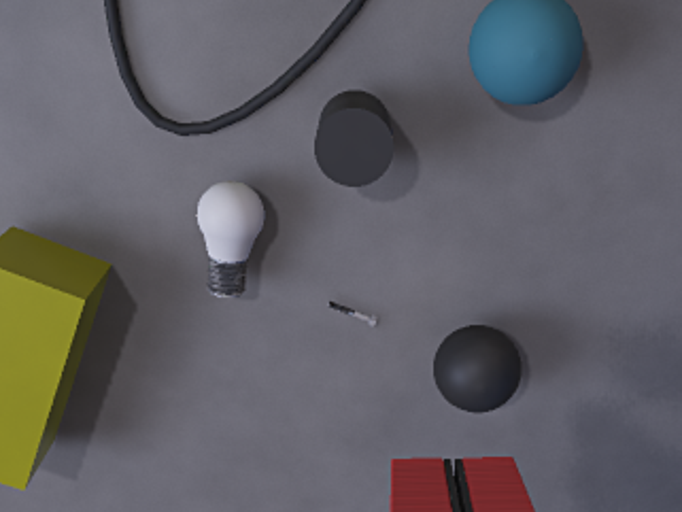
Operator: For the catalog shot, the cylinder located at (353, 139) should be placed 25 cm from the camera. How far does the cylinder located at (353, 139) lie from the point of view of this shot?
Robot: 31.8 cm
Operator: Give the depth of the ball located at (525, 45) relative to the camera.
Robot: 30.1 cm
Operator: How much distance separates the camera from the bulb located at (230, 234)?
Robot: 34.5 cm
